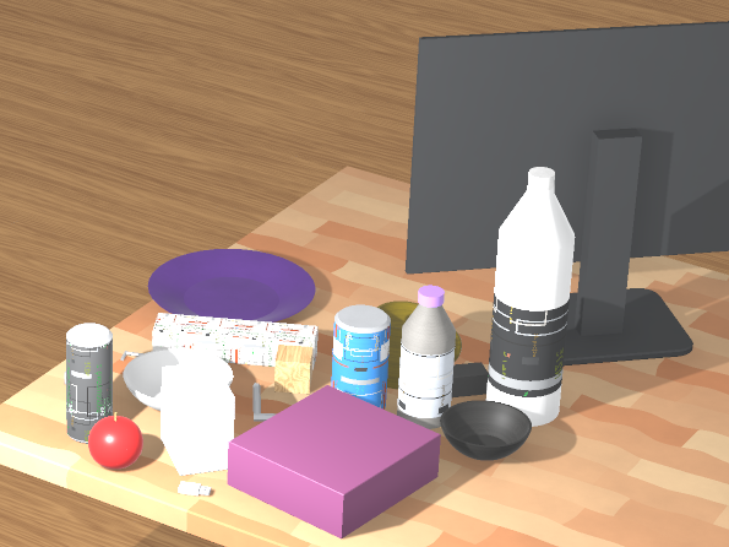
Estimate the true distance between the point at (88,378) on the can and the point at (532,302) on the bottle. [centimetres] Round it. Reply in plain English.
The direct distance between the point at (88,378) on the can and the point at (532,302) on the bottle works out to 52 cm.

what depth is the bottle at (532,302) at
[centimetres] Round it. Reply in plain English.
The depth of the bottle at (532,302) is 309 cm.

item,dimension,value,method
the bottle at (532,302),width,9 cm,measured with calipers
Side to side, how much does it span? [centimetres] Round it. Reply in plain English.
The width across the bottle at (532,302) works out to 9 cm.

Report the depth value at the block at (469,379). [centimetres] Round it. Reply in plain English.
Measured from the camera, the block at (469,379) is 335 cm away.

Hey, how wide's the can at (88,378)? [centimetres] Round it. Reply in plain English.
The physical width of the can at (88,378) comes out to 5 cm.

